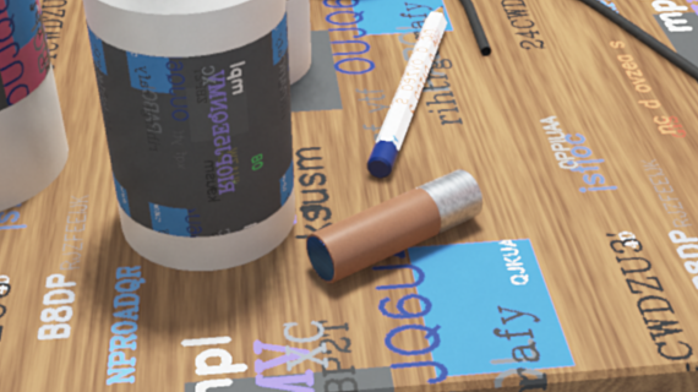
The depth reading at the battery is 381 mm.
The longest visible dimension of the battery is 67 mm.
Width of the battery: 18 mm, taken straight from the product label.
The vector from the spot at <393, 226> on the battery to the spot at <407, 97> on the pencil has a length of 95 mm.
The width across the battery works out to 18 mm.
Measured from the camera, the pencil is 461 mm away.
